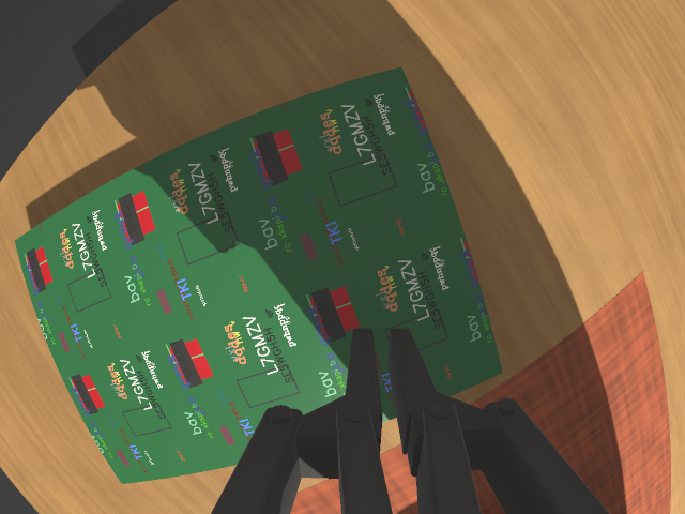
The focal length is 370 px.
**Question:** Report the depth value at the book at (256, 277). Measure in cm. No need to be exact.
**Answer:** 12

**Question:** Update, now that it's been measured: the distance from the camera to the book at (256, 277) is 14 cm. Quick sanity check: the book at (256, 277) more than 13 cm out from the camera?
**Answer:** Yes

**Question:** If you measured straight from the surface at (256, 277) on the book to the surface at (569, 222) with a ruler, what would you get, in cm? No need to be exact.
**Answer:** 16

